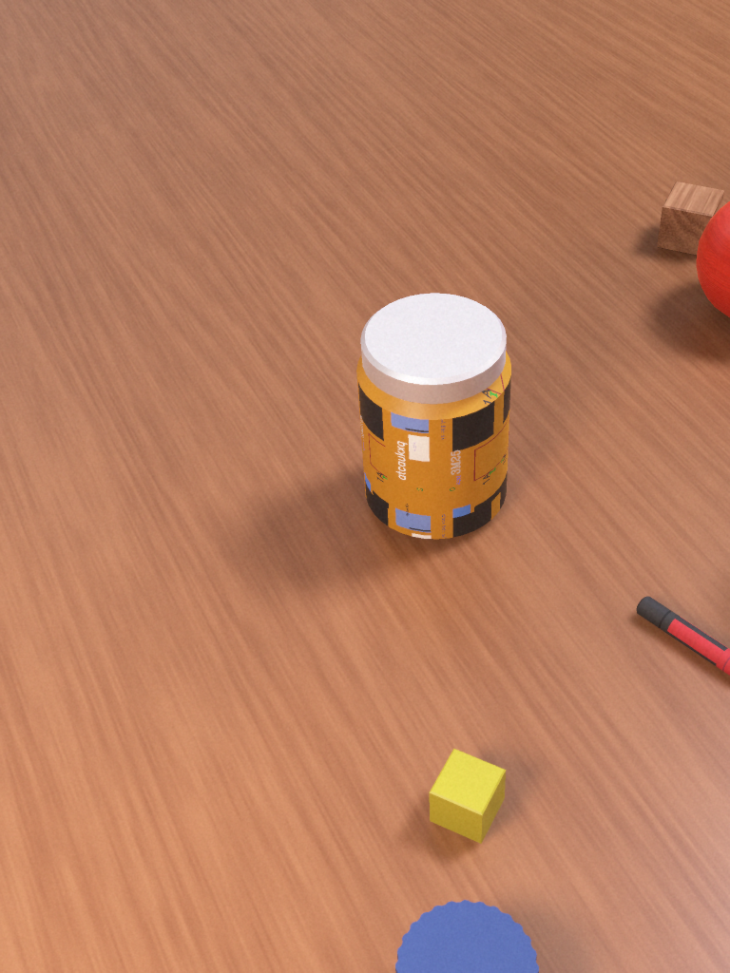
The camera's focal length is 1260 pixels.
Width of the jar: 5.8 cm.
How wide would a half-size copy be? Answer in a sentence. Going by the figure you gave, it's 2.9 cm.
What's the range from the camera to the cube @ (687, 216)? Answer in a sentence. In camera coordinates, the cube @ (687, 216) has a depth of 64.5 cm.
